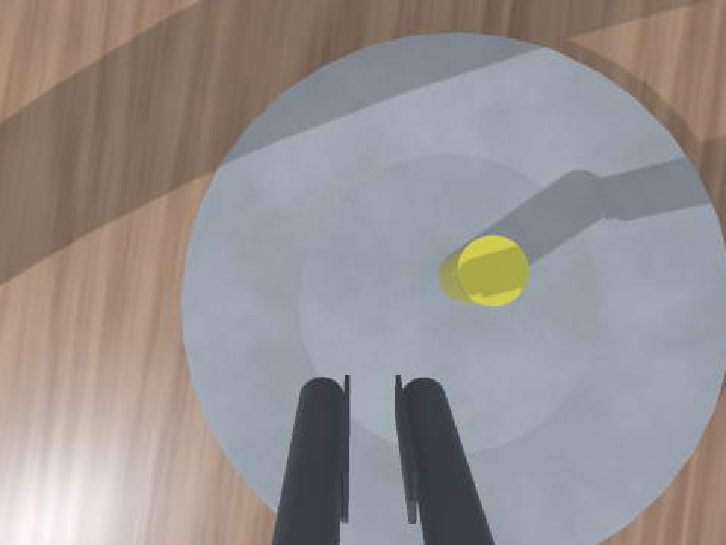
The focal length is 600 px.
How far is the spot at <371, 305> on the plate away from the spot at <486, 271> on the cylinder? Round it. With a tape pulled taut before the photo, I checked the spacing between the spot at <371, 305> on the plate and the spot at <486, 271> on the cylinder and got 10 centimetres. 10 centimetres
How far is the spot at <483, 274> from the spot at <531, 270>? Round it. 9 centimetres
